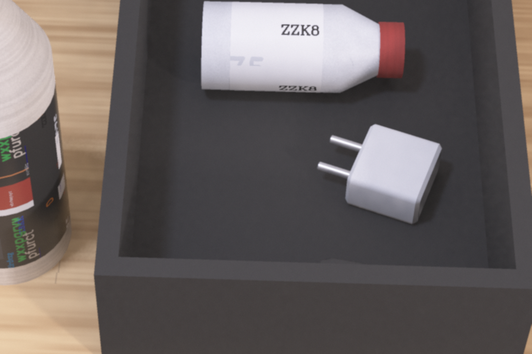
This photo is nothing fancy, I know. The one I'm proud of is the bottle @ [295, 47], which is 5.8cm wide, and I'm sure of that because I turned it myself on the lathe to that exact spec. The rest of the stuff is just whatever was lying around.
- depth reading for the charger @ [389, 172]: 106.2cm.
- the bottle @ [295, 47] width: 5.8cm.
